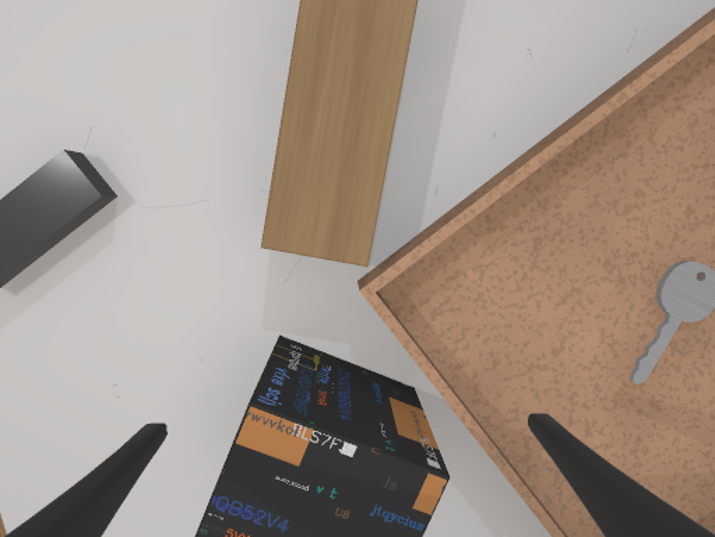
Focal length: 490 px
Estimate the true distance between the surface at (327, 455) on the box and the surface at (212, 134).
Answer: 133 millimetres.
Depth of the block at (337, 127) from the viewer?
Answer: 176 millimetres.
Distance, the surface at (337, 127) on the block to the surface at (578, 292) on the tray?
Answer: 125 millimetres.
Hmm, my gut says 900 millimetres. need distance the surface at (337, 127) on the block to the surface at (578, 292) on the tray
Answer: 125 millimetres.
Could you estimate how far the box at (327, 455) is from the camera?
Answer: 144 millimetres.
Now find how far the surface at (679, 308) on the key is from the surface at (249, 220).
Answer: 187 millimetres.
